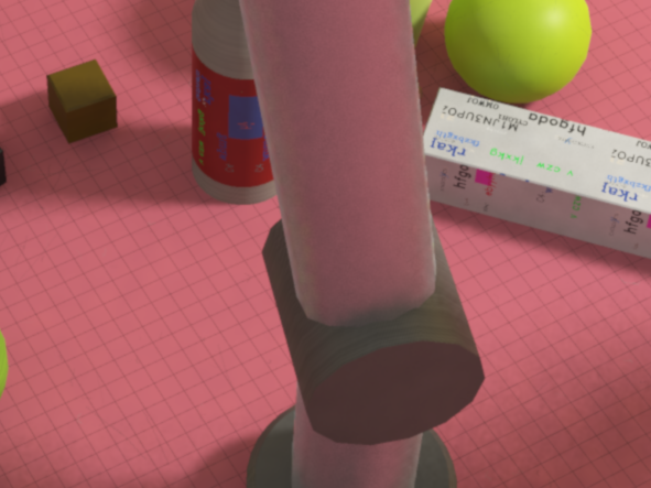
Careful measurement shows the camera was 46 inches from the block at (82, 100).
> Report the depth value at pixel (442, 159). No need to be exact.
45 inches
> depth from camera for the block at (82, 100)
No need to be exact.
46 inches
